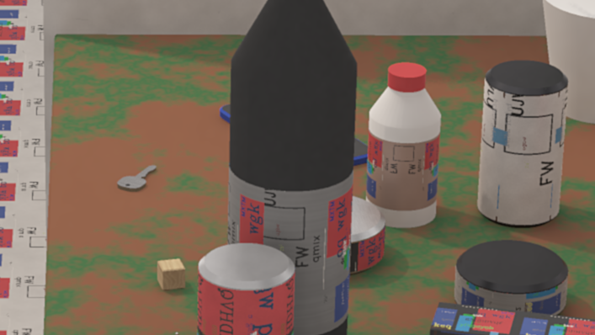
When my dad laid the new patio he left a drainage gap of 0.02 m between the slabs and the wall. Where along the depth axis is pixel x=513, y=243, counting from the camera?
2.19 m
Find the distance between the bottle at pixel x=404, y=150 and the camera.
2.27 m
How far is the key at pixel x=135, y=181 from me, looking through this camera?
2.35 m
